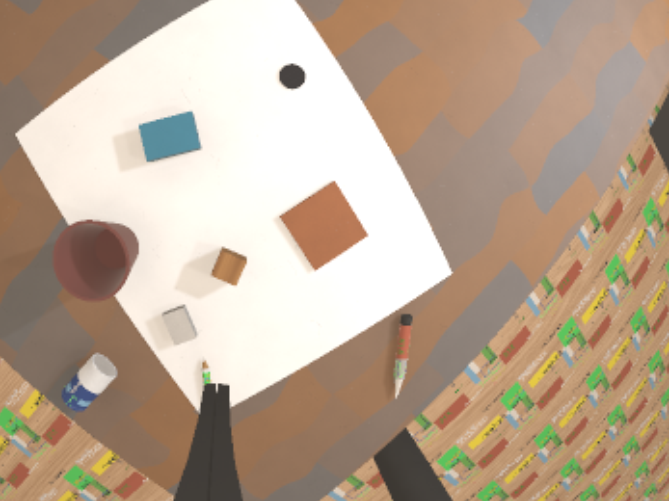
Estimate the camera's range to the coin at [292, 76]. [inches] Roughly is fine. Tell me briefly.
Its depth is about 16 inches.
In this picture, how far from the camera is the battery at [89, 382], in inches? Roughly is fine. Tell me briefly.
Close to 15 inches.
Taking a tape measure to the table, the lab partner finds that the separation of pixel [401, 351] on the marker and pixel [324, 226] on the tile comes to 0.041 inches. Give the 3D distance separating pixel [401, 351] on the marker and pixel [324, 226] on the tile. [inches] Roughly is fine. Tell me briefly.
About 6 inches, going by the photo. Is 0.041 inches a typo?
